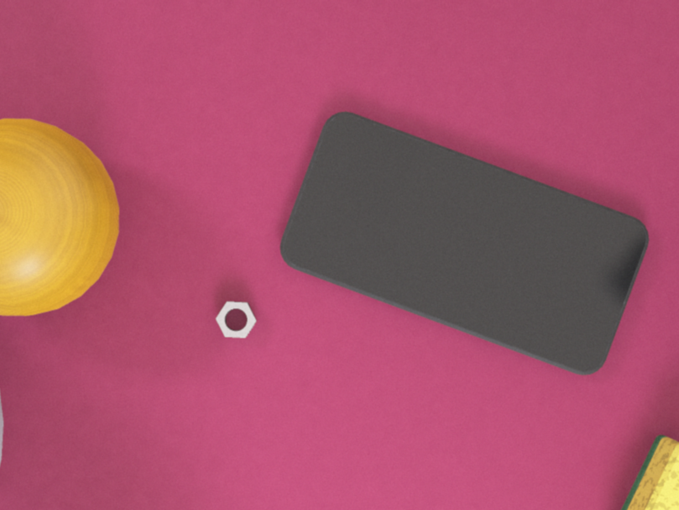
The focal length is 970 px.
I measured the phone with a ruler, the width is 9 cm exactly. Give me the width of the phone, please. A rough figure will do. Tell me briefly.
9 cm
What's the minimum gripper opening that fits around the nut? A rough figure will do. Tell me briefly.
2 cm wide.
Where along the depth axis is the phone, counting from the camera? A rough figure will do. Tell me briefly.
53 cm from the camera.
